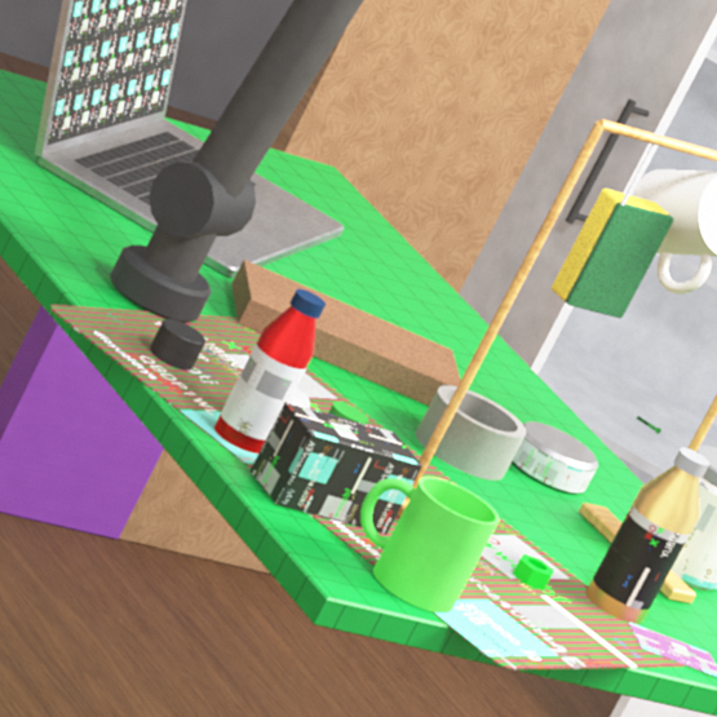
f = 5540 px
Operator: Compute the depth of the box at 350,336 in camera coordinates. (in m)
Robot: 5.35
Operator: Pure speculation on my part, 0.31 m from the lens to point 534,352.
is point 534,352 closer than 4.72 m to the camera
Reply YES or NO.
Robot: NO
